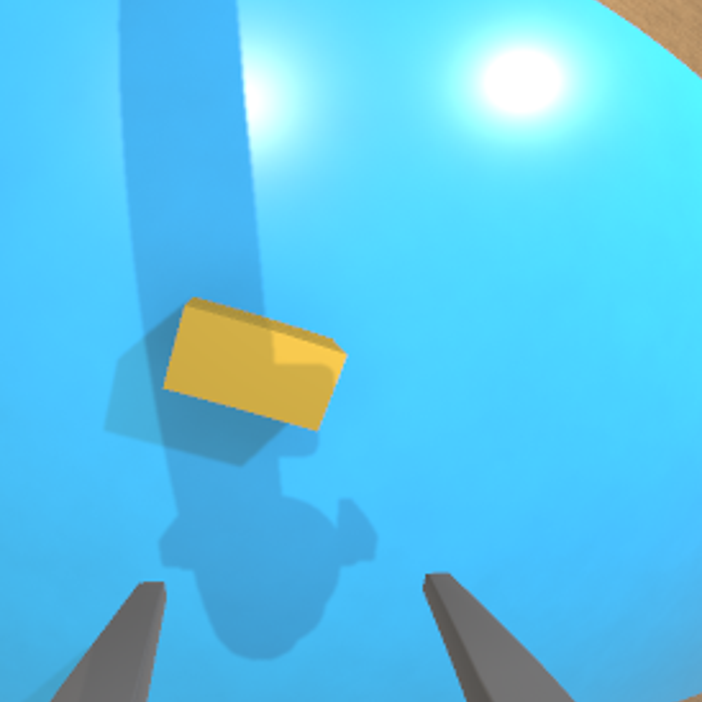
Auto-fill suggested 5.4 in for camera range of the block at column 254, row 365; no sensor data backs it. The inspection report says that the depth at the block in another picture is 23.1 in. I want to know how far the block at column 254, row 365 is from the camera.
7 in
